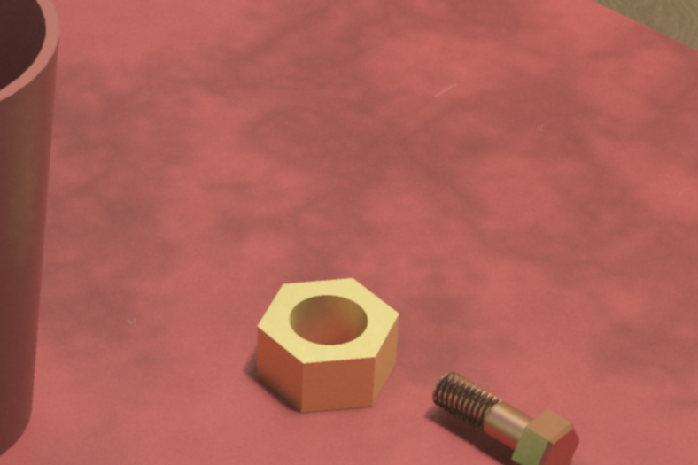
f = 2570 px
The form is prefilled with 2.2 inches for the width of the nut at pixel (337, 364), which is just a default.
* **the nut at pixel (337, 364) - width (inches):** 1.4
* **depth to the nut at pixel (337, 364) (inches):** 25.6
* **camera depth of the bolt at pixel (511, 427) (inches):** 25.2
